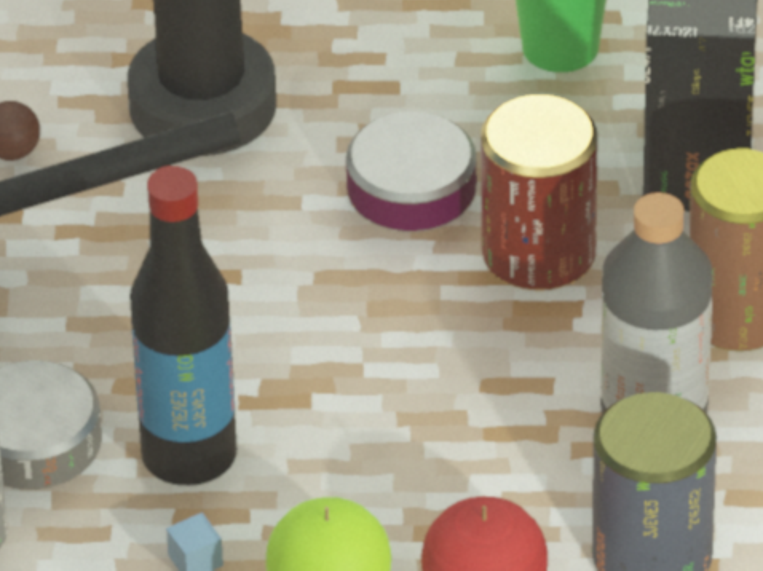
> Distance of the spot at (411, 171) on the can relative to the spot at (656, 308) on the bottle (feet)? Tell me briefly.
The distance is about 0.9 feet.
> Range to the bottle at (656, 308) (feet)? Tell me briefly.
10.7 feet or so.
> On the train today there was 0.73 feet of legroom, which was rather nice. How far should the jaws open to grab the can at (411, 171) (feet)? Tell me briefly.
Just about 0.3 feet.
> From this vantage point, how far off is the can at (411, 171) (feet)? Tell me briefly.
I'd estimate 11.3 feet.
